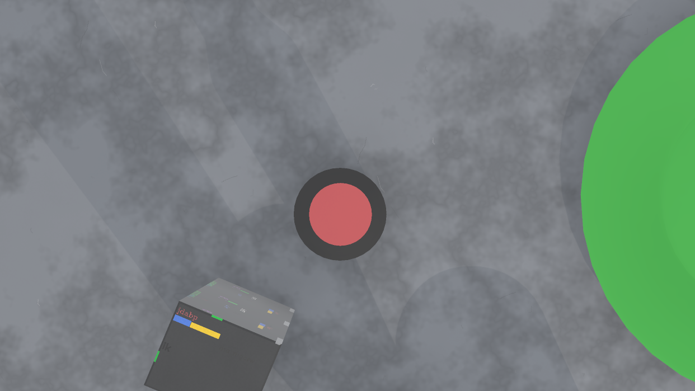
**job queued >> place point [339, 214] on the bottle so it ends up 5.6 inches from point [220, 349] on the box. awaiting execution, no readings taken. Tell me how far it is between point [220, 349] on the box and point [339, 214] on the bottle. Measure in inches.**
4.3 inches

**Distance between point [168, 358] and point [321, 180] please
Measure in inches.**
5.7 inches

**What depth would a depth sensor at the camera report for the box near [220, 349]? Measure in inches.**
20.8 inches

